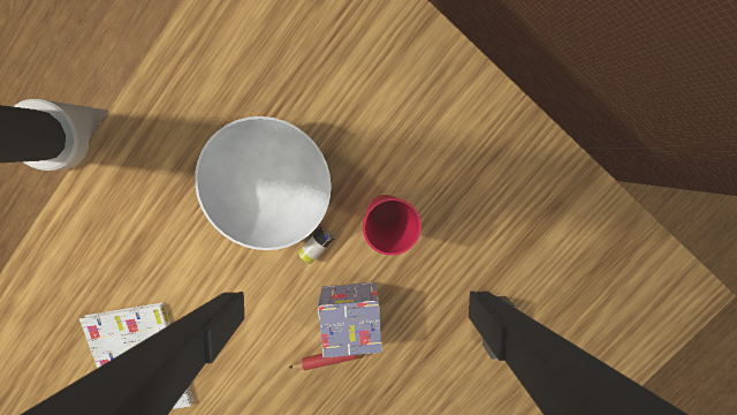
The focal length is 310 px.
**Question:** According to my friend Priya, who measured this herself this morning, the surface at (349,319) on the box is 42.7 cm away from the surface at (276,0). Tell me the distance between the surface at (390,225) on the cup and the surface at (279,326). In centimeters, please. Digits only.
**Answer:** 23.6

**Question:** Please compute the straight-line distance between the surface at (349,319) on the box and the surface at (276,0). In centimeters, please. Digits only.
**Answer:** 42.7

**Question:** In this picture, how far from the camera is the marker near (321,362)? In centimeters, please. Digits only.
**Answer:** 48.1

